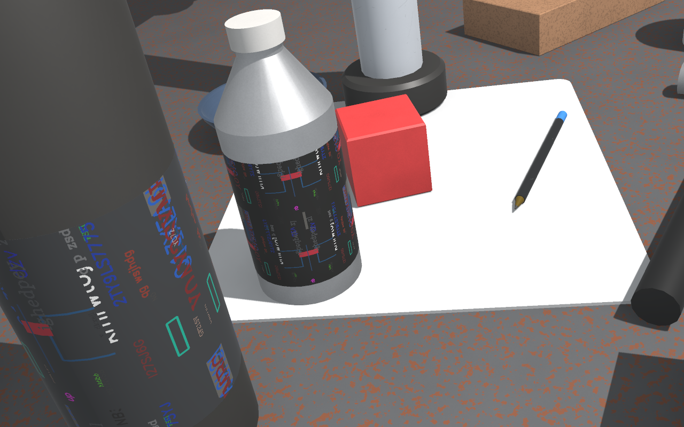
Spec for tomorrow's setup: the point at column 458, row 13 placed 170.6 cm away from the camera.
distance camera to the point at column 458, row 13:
84.8 cm.
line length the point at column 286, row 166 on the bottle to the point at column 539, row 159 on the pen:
22.7 cm.
